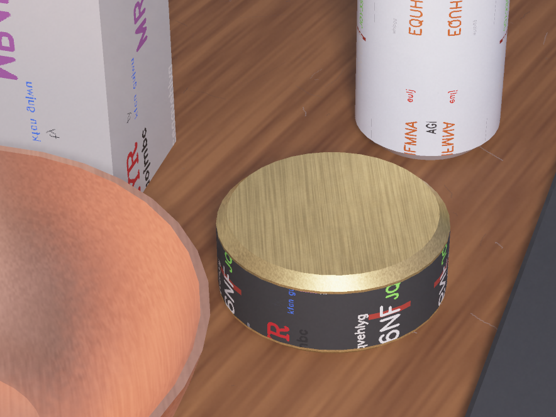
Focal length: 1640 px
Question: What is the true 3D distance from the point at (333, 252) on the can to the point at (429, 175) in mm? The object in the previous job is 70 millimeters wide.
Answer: 113 millimeters.

